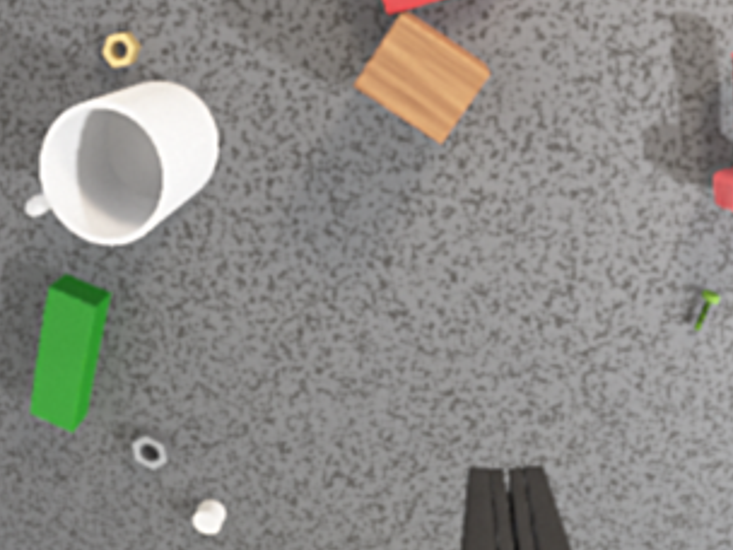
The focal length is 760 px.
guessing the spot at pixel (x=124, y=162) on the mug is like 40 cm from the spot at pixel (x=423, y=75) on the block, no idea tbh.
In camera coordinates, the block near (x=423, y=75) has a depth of 38 cm.
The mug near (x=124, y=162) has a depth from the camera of 48 cm.
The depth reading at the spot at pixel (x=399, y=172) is 46 cm.
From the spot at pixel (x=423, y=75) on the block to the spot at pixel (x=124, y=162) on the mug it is 21 cm.
